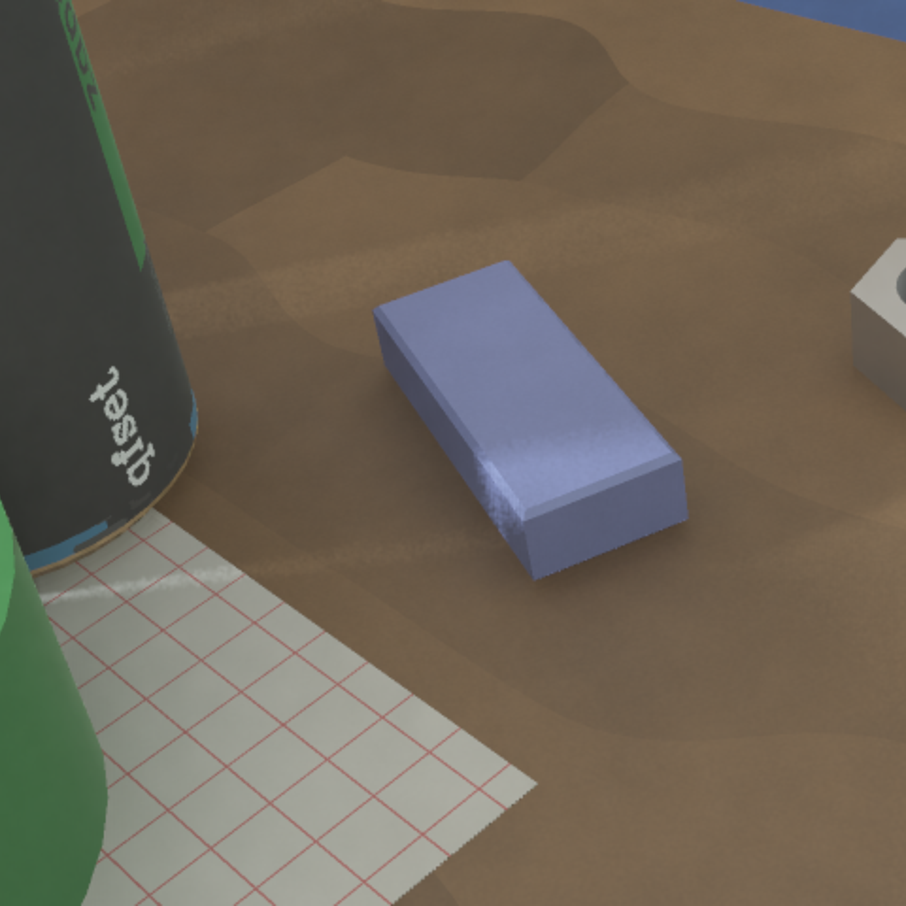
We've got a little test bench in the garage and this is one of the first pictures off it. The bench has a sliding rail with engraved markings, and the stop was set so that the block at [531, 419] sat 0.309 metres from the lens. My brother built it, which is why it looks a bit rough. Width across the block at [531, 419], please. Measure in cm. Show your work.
Depth ~ 30.9 cm (as stated)
Endpoints: (456, 465), (599, 366)
Apparent size = sqrt((599 - 456)**2 + (465 - 366)**2) = 174 px
Focal length ~ 1870 px
True size = depth * apparent size / focal length = 30.9 * 174 / 1870 = 2.9 cm
